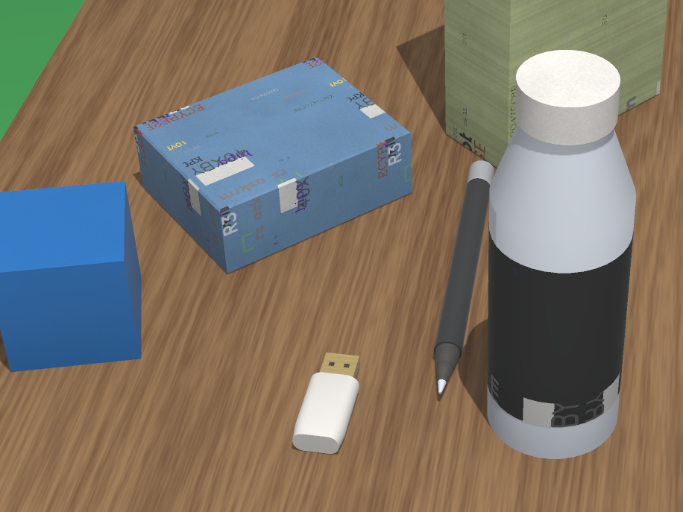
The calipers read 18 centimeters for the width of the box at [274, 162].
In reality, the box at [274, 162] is 18 centimeters wide.
